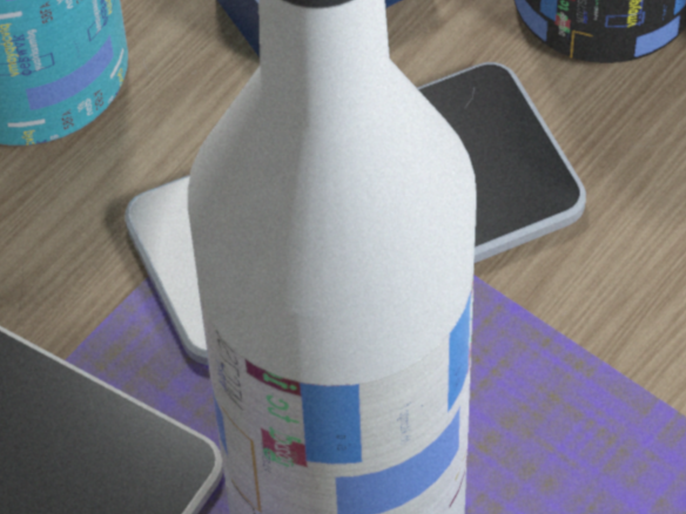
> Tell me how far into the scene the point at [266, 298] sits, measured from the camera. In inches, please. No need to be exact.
26
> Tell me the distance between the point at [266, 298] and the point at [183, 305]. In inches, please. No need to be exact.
8
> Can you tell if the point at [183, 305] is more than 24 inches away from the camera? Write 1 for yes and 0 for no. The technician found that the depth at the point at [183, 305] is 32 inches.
1
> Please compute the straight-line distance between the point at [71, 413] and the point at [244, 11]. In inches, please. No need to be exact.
6
